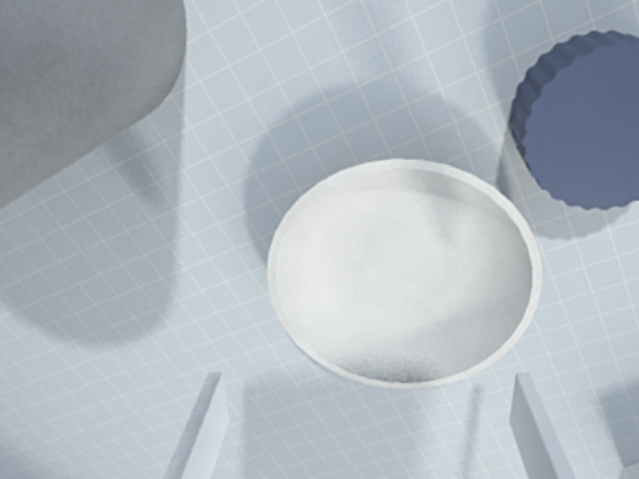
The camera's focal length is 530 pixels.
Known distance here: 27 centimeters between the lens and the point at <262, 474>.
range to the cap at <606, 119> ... 14.1 centimeters
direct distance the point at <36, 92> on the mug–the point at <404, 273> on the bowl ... 13.2 centimeters
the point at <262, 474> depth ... 27 centimeters
